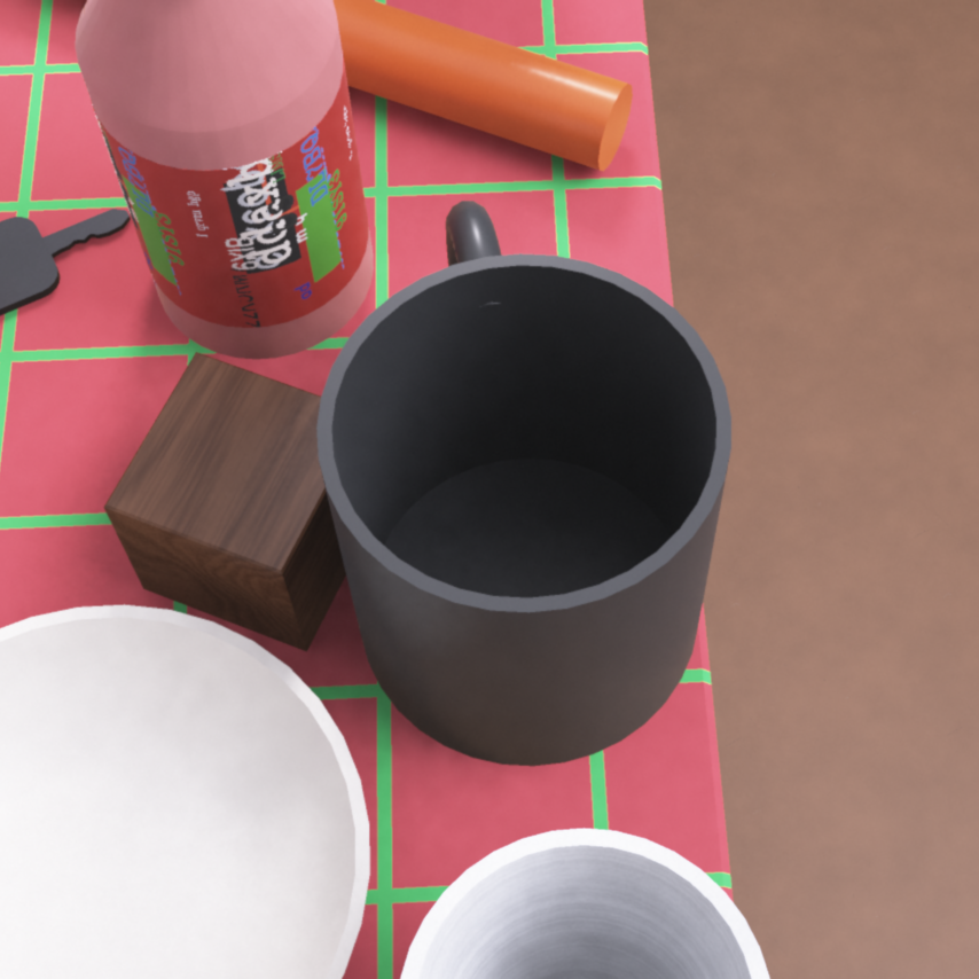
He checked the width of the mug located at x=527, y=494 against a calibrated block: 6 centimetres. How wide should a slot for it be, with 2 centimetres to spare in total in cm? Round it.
8
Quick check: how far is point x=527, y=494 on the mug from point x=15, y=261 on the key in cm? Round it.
12
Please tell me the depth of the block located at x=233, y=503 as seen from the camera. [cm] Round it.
29
